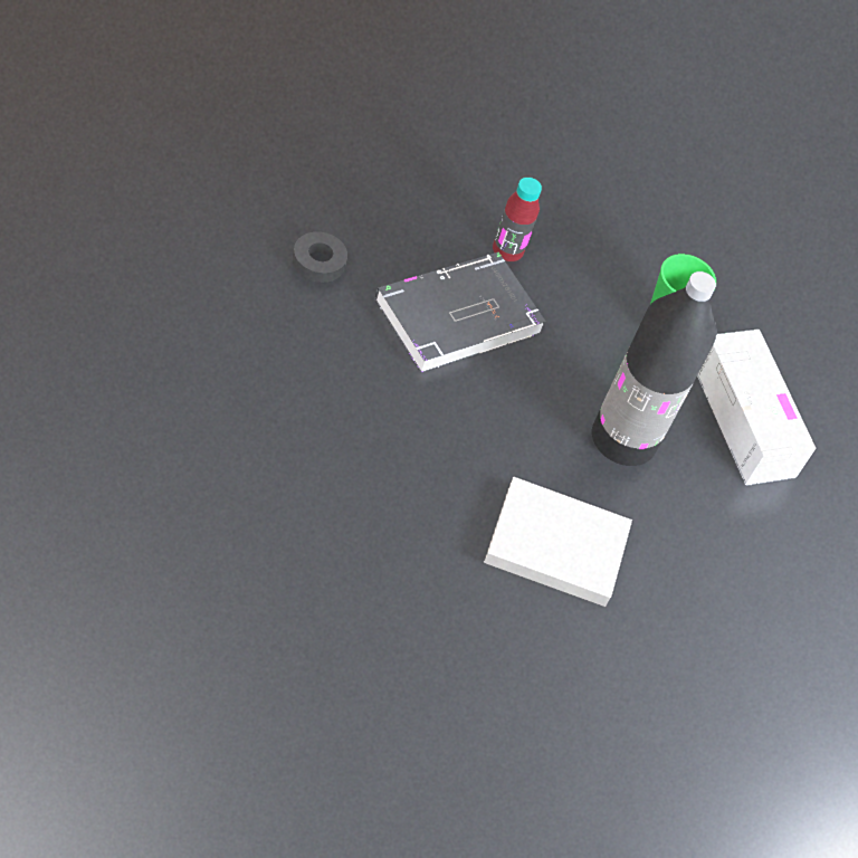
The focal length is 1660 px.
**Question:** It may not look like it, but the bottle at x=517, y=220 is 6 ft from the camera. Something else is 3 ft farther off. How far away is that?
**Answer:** 9 ft

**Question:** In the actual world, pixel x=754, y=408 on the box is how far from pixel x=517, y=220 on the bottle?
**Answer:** about 1 ft

